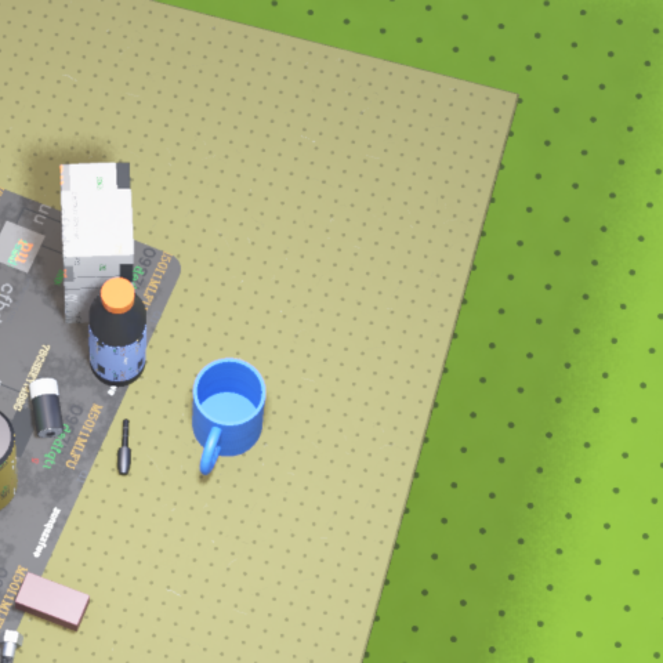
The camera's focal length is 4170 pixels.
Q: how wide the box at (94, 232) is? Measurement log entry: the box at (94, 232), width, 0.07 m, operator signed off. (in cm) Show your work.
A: Actual size ≈ 7.0 cm, as given
So the width is 7.0 cm.
